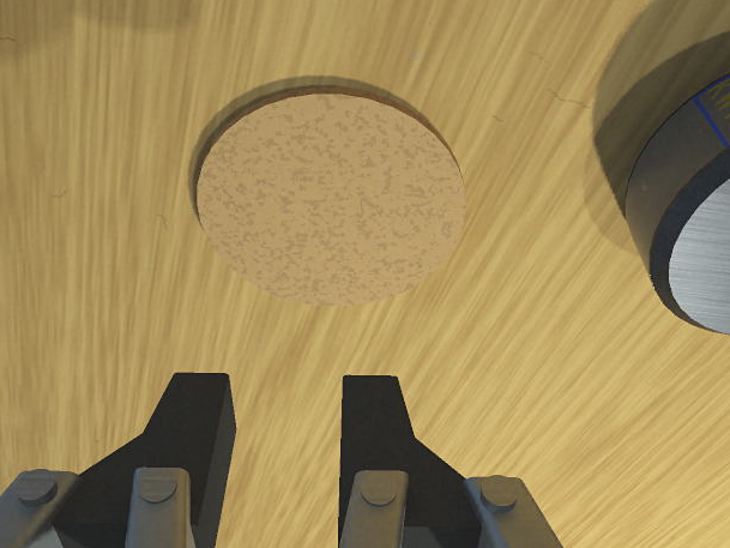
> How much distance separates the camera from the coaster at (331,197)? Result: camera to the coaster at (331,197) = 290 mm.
From what you told me, 290 mm.
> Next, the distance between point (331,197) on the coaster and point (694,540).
It comes to 413 mm.
